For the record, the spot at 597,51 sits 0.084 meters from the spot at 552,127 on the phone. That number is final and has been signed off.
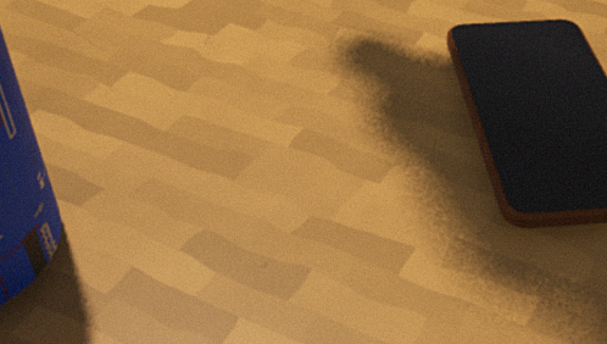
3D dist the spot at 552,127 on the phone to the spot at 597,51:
0.084 meters
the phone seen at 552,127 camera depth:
0.375 meters
